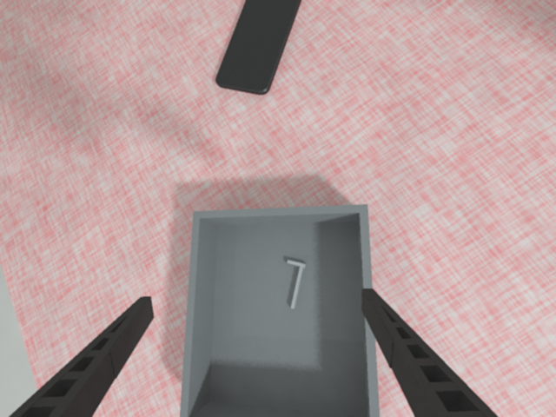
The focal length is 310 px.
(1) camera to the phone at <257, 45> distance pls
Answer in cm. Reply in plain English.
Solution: The scene depth at the phone at <257, 45> is 36.7 centimetres.
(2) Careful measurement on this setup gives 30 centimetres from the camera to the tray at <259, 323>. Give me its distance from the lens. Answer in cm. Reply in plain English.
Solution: The scene depth at the tray at <259, 323> is 30 centimetres.
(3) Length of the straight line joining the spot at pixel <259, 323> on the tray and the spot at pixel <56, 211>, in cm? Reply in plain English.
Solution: The direct distance between the spot at pixel <259, 323> on the tray and the spot at pixel <56, 211> works out to 29 centimetres.
